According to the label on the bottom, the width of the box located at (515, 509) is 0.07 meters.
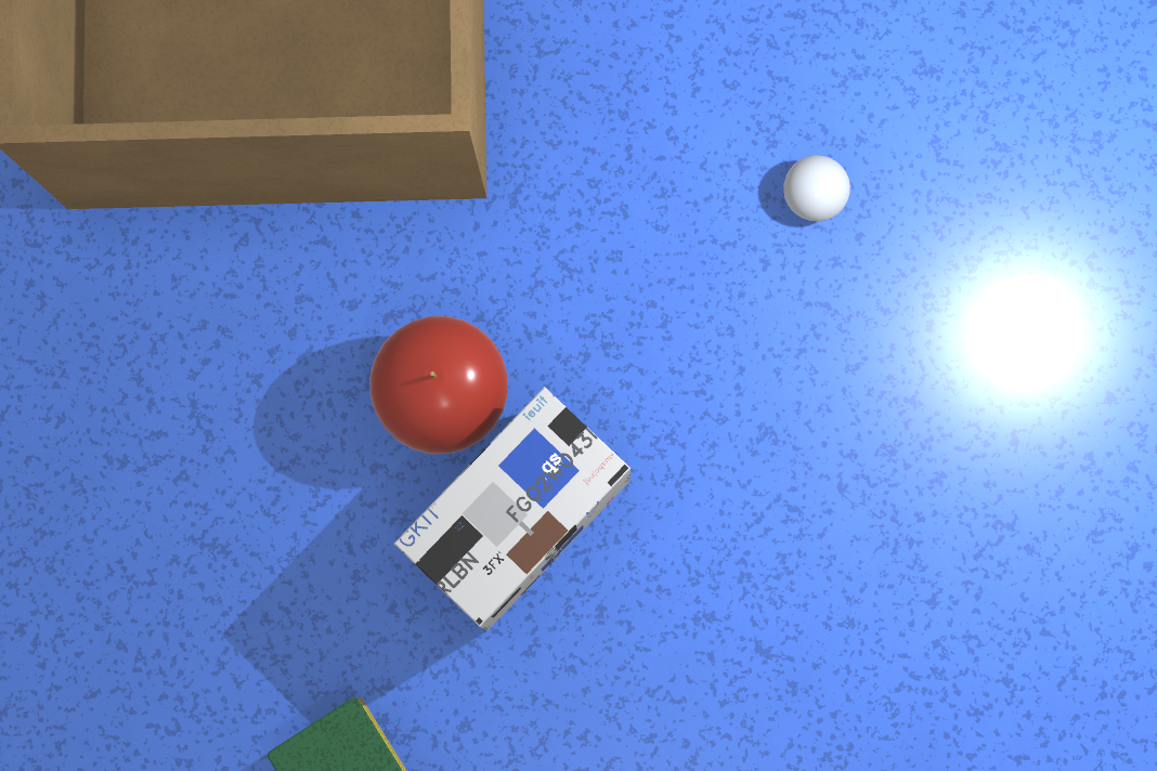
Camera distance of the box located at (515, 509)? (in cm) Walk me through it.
True span ≈ 7.0 cm (your figure)
Edge pixels: (469, 464), (560, 552)
Span in the image = √((560 - 469)² + (552 - 464)²) = 127 px
Focal length ≈ 2280 px
Distance = focal length · true span / span in the image = 2280 · 7.0 / 127 = 125.7 cm
